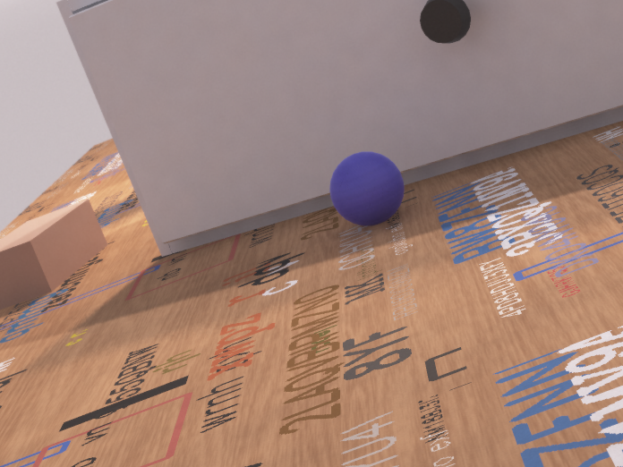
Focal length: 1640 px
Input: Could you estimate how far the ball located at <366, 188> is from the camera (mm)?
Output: It's roughly 859 mm from the lens.
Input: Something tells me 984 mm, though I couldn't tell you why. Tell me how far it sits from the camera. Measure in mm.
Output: Close to 859 mm.
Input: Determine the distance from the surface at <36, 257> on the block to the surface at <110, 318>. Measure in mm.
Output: It's about 191 mm.
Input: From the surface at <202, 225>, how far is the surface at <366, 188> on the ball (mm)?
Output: Straight line: 192 mm.
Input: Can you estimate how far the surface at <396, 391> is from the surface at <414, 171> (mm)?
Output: That's roughly 404 mm.
